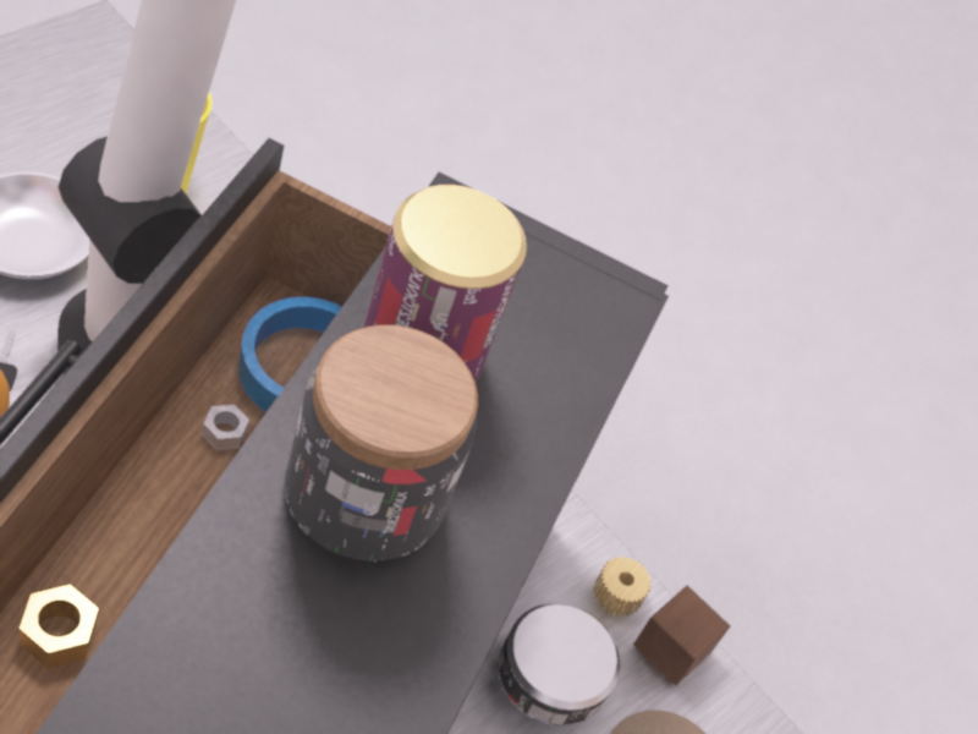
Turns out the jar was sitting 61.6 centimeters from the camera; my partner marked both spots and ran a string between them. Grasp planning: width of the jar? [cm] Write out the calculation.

Distance from the camera = 61.6 cm (given)
Edges: (299, 416), (461, 470)
Size in the image = sqrt((461 - 299)^2 + (470 - 416)^2) = 171 px
Focal length ≈ 1560 px
Real size = distance from the camera * size in the image / focal length = 61.6 * 171 / 1560 = 6.8 cm
